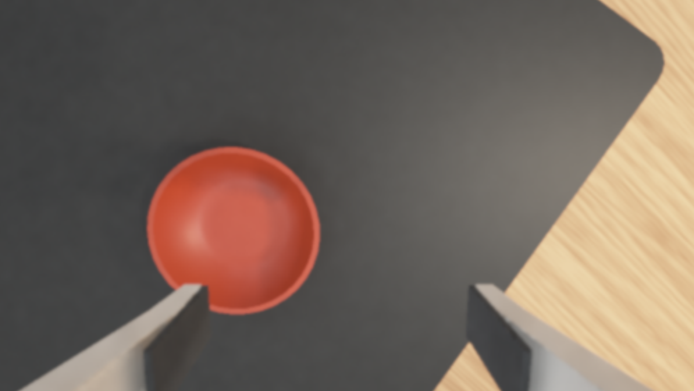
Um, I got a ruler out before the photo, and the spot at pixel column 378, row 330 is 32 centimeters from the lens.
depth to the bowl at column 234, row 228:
30 centimeters.
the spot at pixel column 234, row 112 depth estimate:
29 centimeters.
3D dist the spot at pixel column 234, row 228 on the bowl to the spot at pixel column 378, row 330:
15 centimeters.
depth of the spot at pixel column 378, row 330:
32 centimeters.
